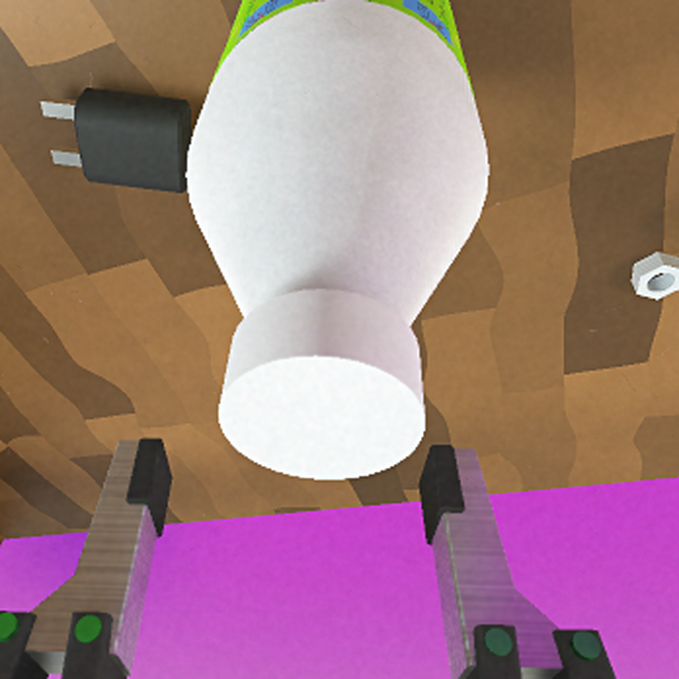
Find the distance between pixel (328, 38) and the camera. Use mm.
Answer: about 108 mm
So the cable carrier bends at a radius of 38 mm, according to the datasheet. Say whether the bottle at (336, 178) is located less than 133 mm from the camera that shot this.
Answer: yes
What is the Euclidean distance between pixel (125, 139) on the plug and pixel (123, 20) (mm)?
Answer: about 44 mm
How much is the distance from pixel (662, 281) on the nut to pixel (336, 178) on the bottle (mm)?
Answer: about 271 mm
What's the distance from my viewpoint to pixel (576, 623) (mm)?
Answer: about 2356 mm
